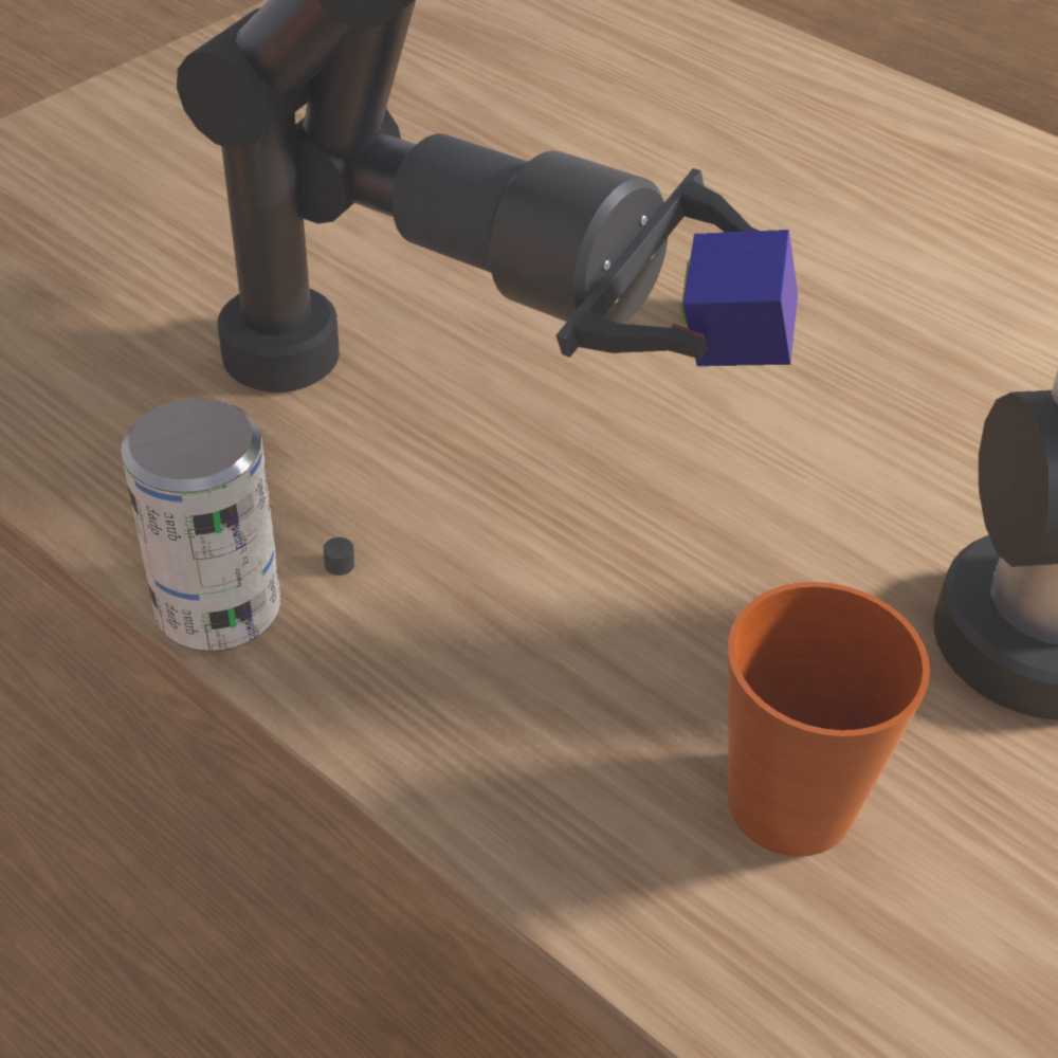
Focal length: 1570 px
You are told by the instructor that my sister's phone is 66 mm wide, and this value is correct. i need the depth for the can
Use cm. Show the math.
Physical size ≈ 6.4 cm
Edges: (139, 537), (269, 511)
Apparent size = √((269 - 139)² + (537 - 511)²) = 133 px
Distance from the camera = focal length × physical size / apparent size = 1570 × 6.4 / 133 = 75.5 cm
